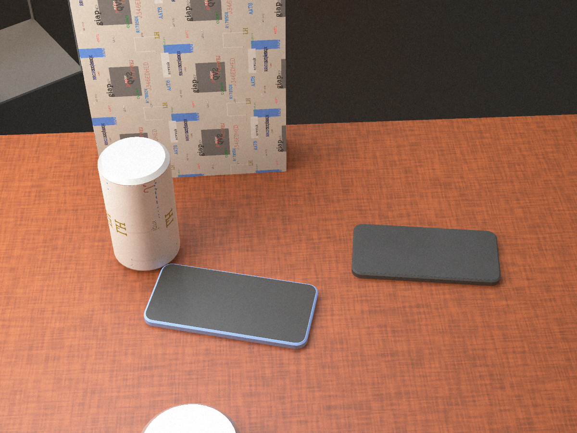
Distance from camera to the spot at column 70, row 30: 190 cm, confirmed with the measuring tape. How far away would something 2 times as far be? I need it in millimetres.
That would be 3800 millimetres.
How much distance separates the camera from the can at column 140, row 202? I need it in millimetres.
Depth: 669 millimetres.
